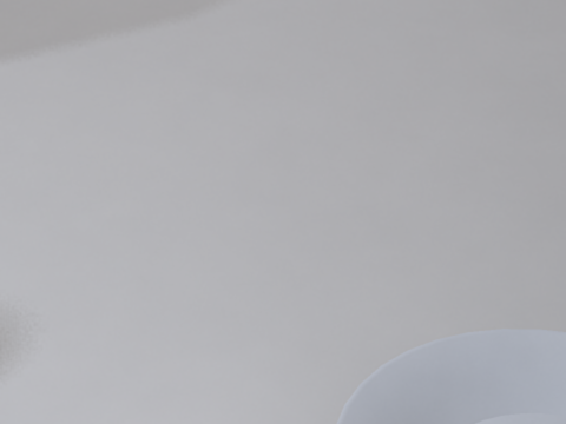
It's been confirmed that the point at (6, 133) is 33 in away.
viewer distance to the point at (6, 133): 33 in
